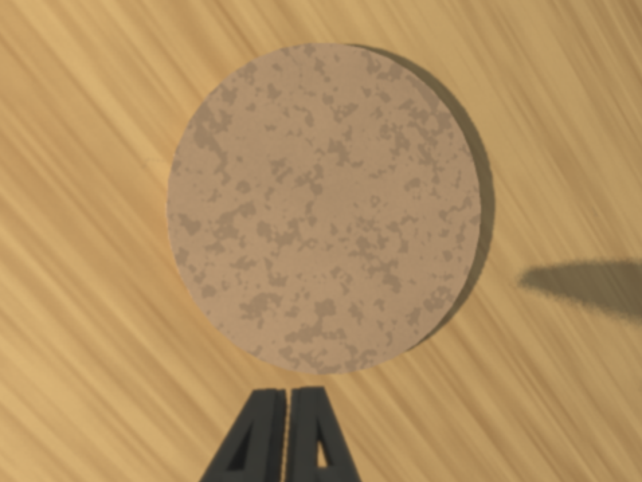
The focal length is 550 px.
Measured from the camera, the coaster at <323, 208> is 14.3 cm away.
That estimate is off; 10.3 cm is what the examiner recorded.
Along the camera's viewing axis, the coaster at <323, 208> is 10.3 cm out.
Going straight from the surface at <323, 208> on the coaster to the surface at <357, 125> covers 1.7 cm.
